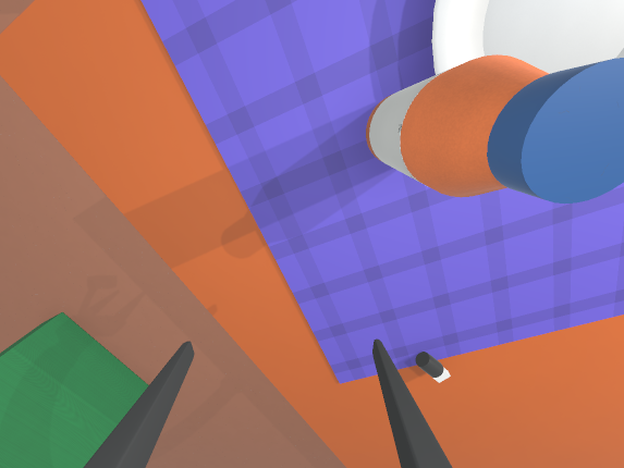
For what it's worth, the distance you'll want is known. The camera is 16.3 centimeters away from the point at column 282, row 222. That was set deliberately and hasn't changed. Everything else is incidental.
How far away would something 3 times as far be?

48.9 centimeters.

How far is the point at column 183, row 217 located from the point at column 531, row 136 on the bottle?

Roughly 17.2 centimeters.

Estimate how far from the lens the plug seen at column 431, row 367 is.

Roughly 19.4 centimeters.

